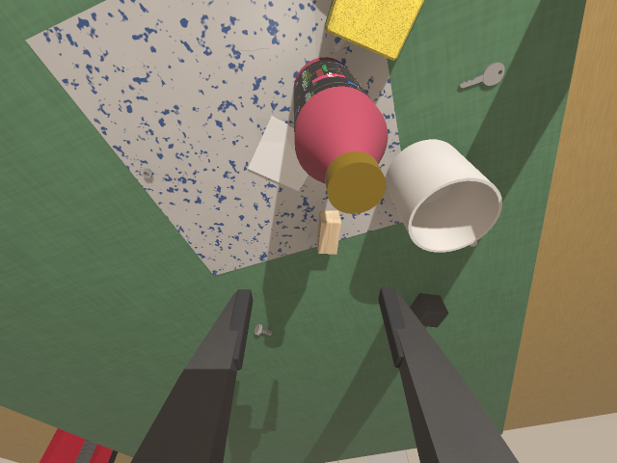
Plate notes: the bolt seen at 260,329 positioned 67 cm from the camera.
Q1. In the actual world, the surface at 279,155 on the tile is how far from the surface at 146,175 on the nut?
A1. approx. 19.8 cm

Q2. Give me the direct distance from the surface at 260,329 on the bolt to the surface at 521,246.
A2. approx. 56 cm

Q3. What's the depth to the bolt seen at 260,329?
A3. 67 cm

